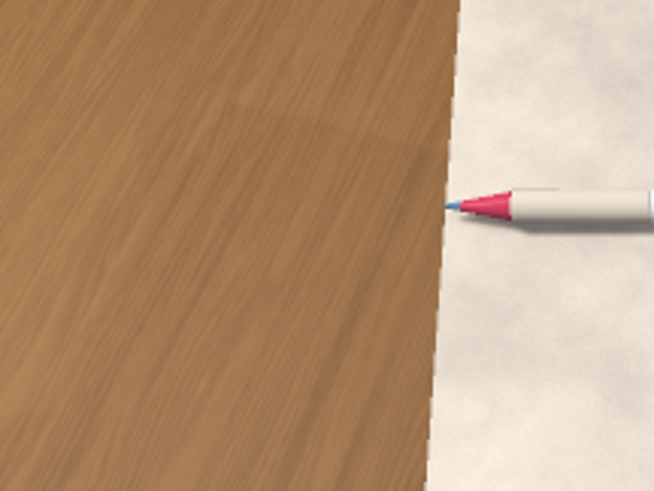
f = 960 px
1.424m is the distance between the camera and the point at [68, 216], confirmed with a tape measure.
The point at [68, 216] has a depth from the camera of 1.424m.
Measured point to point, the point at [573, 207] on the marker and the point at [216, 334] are 0.908m apart.
